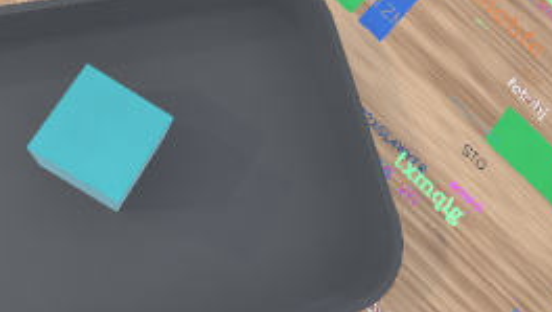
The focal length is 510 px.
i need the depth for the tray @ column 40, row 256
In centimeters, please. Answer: 23.5 cm
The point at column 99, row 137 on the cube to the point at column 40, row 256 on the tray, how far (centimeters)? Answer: 7.2 cm
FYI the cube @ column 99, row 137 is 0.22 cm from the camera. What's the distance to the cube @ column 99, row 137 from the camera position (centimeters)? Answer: About 21 cm, going by the photo. Is 0.22 cm a typo?
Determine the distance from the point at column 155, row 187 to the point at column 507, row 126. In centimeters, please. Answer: 22.4 cm
